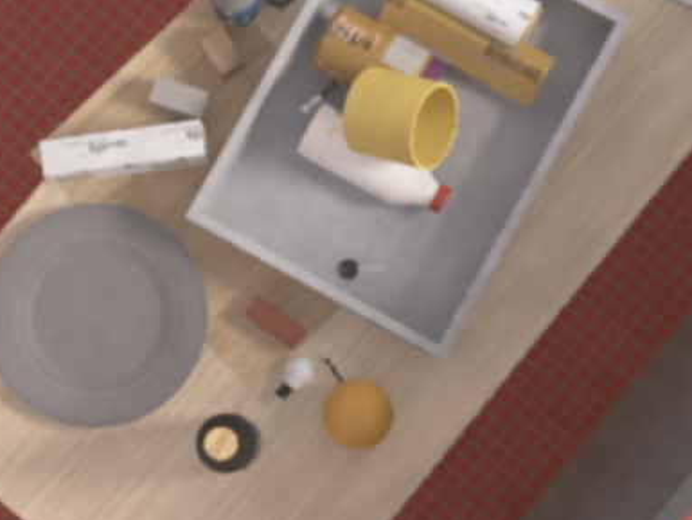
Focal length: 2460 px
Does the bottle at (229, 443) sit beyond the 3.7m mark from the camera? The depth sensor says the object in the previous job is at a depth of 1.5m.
No

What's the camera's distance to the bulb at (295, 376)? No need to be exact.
Around 2.5m

